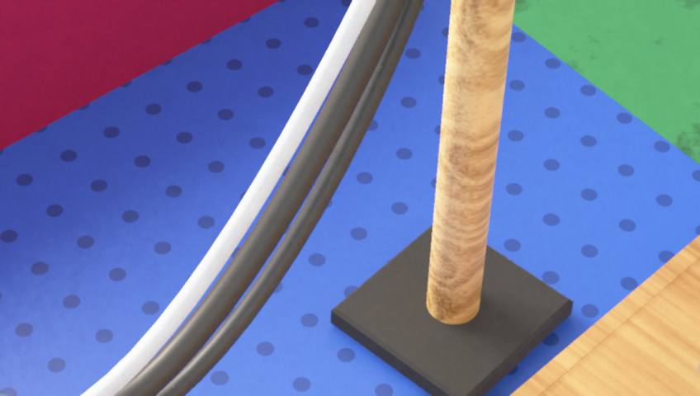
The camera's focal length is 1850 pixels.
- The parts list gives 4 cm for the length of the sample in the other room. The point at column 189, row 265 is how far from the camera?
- About 107 cm
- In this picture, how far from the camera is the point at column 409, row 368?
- About 101 cm
